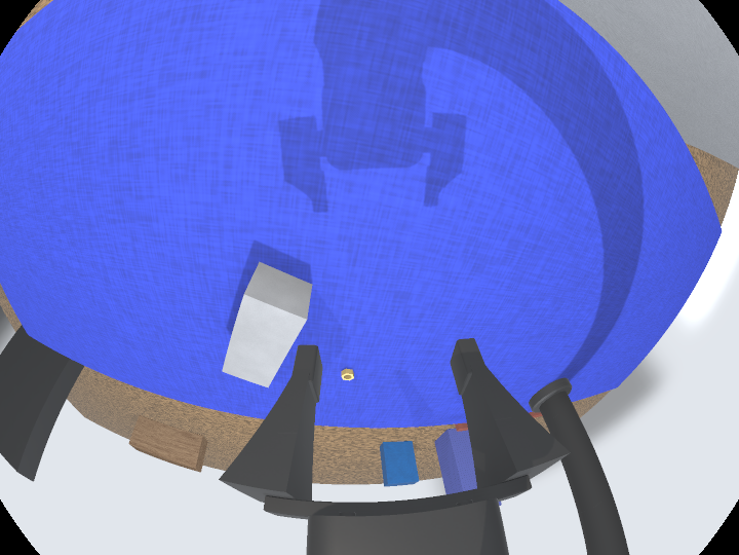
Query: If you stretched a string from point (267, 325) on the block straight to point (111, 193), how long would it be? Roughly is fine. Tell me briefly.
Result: It comes to 18 centimetres.
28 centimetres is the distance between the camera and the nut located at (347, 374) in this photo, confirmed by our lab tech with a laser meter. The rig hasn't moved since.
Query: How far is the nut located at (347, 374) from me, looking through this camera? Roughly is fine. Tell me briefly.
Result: That's given as 28 centimetres.
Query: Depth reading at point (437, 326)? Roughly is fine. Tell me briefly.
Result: It's 26 centimetres away.
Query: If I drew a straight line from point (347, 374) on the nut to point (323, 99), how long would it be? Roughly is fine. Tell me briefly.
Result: 26 centimetres
